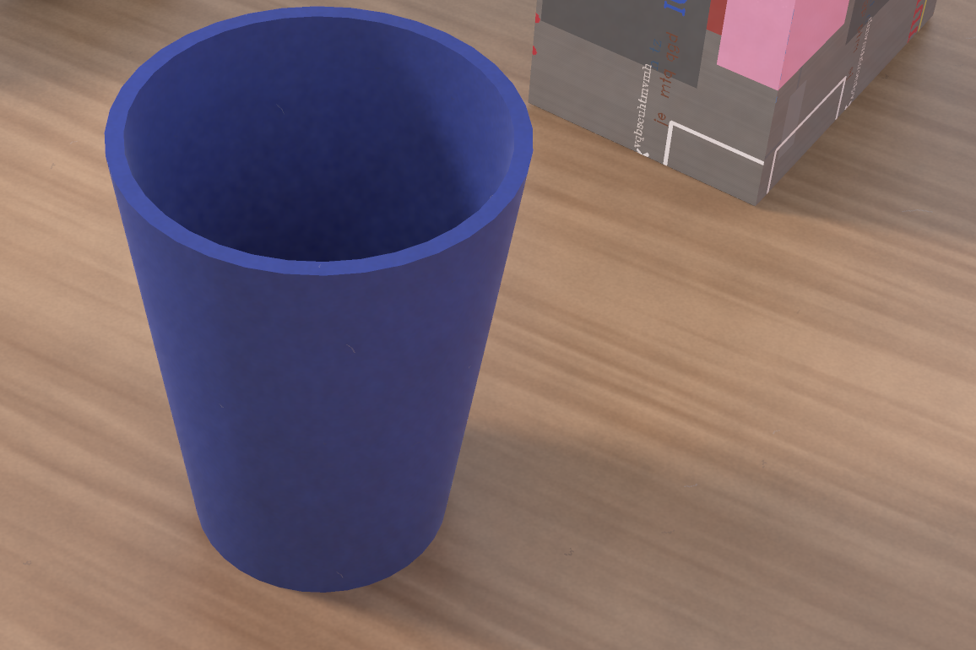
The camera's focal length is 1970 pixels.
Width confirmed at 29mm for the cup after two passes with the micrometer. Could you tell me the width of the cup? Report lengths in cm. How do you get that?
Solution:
True span ≈ 2.9 cm (from the question)
So the width is 2.9 cm.
